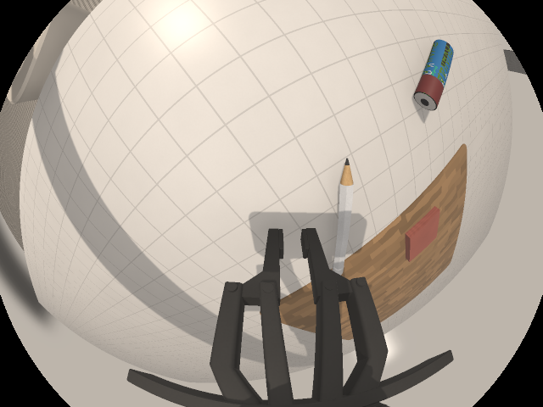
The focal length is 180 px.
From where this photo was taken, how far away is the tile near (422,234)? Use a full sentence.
Measured from the camera, the tile near (422,234) is 13 centimeters away.

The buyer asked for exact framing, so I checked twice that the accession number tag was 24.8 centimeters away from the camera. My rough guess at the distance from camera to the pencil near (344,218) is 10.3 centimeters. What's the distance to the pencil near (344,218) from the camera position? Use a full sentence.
Relative to the camera, the pencil near (344,218) sits at a depth of 10.1 centimeters.

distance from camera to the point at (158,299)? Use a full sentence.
The camera is separated from the point at (158,299) by 13 centimeters.

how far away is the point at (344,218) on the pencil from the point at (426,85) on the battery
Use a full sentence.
Measured in 3D, the distance from the point at (426,85) on the battery to the point at (344,218) on the pencil is 10.6 centimeters.

